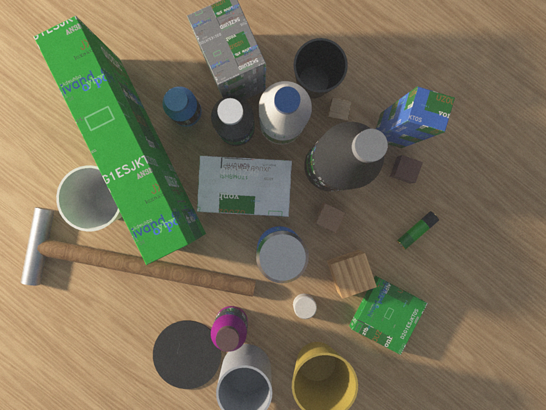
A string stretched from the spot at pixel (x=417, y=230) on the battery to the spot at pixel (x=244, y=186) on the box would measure 0.261 m.
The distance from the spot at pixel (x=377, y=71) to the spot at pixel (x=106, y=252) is 0.475 m.
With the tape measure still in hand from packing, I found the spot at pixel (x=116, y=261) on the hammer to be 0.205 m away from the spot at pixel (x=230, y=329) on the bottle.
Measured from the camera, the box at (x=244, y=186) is 0.749 m away.
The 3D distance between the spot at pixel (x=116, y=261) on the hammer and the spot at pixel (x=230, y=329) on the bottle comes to 0.205 m.
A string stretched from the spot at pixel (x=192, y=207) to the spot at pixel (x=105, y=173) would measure 0.204 m.
